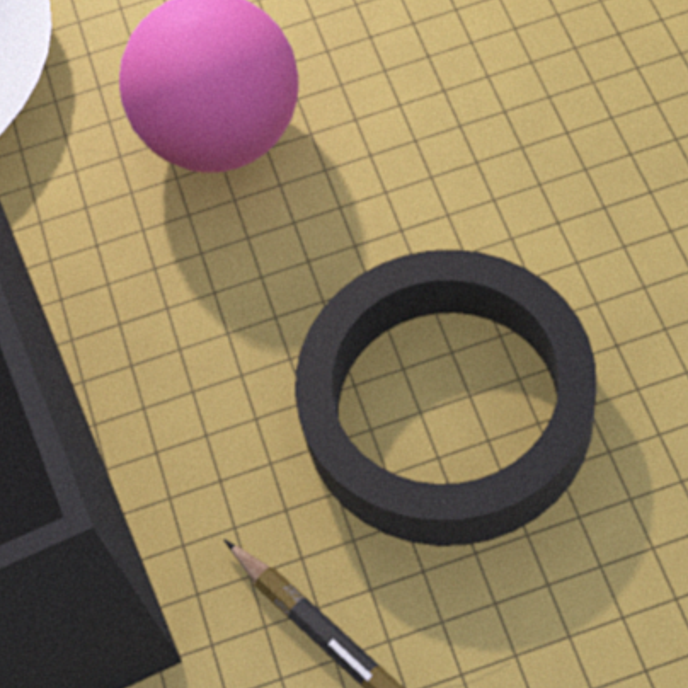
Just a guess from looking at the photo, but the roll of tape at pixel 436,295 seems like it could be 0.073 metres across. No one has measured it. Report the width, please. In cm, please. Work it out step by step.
Depth ≈ 51.2 cm
Edges: (295, 397), (595, 397)
Apparent size = 595 - 295 = 300 px
Focal length ≈ 1540 px
True size = depth * apparent size / focal length = 51.2 * 300 / 1540 = 10.0 cm
